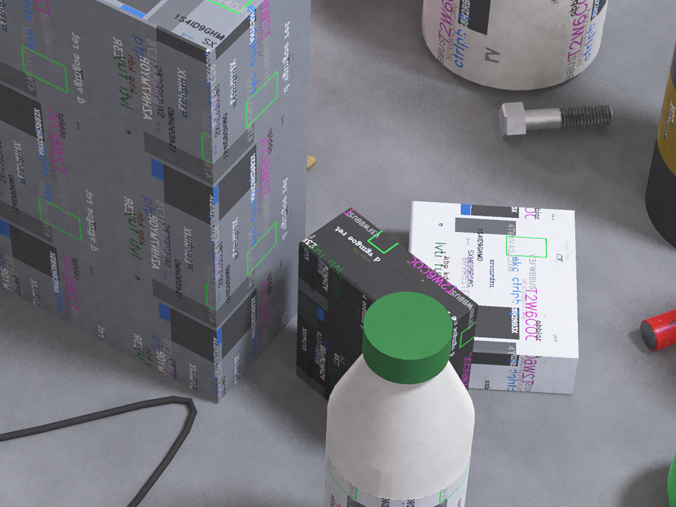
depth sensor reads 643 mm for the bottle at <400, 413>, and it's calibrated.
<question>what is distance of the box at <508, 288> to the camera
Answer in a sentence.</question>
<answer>The camera is 806 mm from the box at <508, 288>.</answer>
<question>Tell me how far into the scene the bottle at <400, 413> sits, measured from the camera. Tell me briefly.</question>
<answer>From what you told me, 643 mm.</answer>
